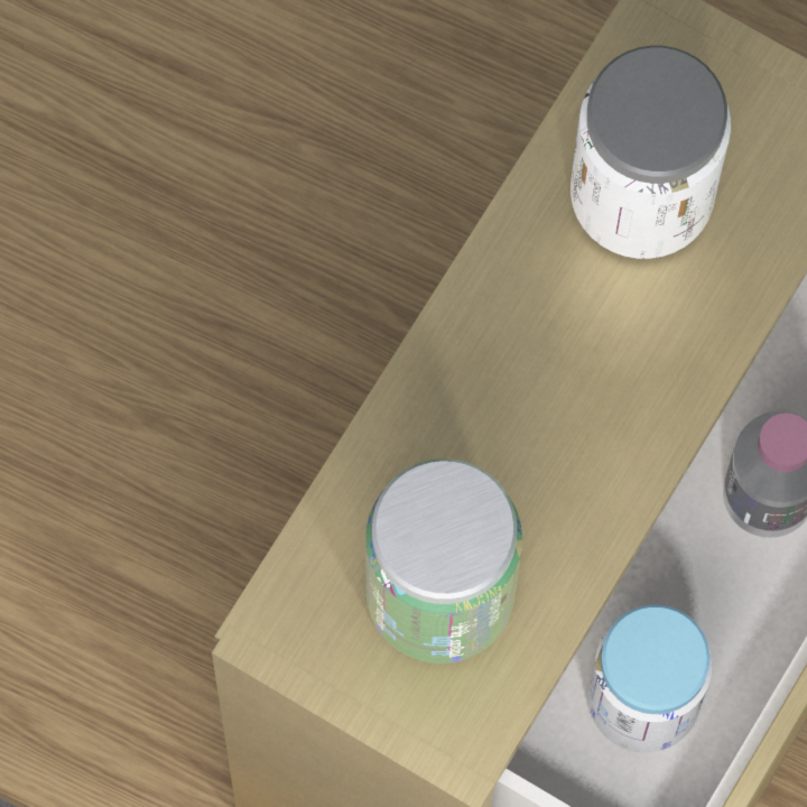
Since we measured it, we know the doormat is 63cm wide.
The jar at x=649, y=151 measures 8cm across.
